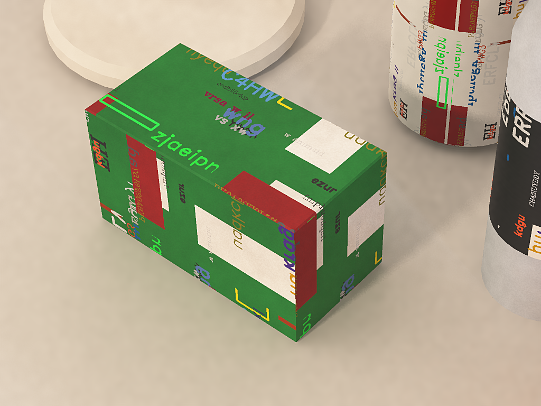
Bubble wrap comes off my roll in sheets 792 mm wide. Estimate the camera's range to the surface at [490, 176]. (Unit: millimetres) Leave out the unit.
661

